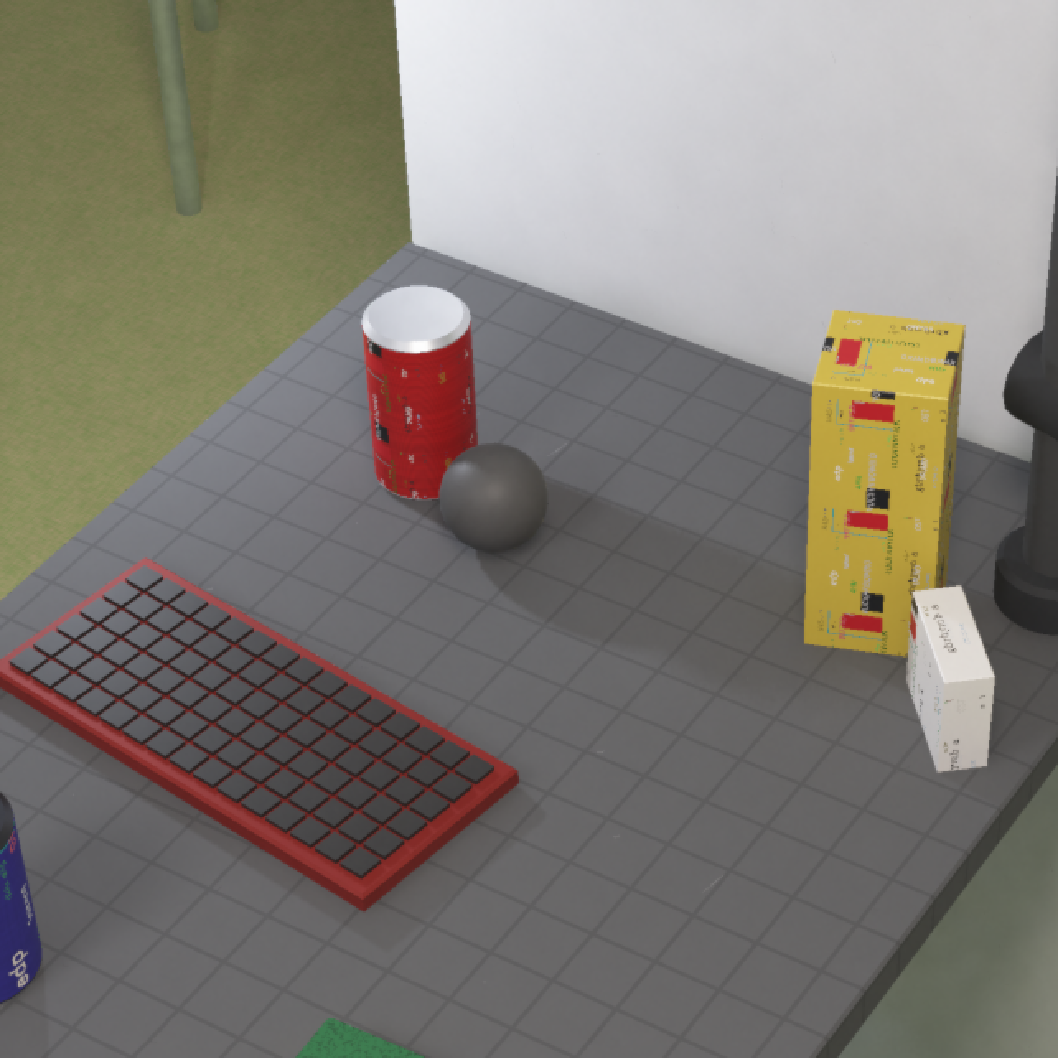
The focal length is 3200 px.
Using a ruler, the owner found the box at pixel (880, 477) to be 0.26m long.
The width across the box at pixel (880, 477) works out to 0.11m.
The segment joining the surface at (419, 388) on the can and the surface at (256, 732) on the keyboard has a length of 0.32m.
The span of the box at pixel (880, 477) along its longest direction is 0.26m.
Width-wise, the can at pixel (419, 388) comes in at 0.08m.
